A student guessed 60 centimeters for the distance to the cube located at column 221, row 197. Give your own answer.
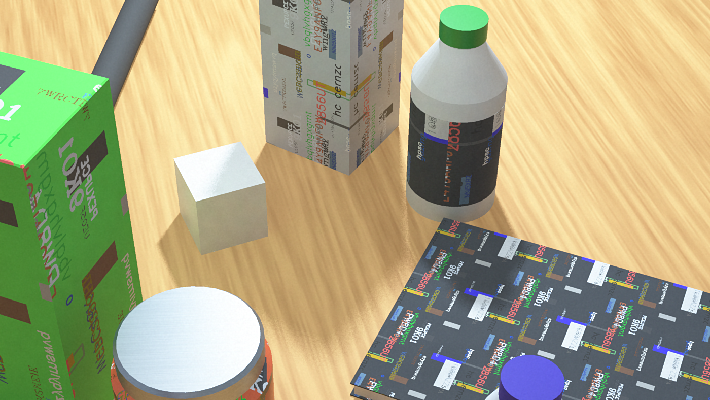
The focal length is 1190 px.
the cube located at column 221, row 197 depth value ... 75 centimeters
